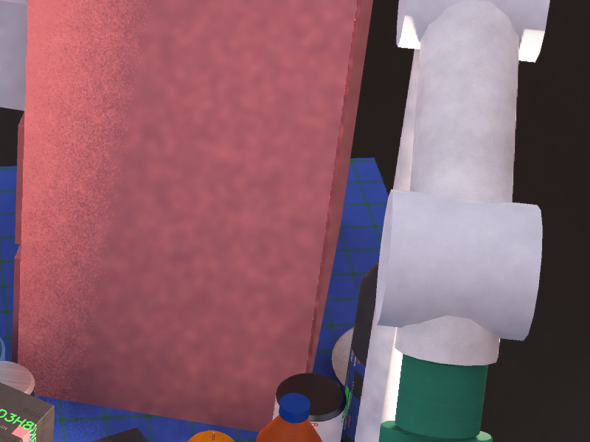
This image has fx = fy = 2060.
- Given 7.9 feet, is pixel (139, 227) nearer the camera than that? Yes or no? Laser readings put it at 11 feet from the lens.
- no
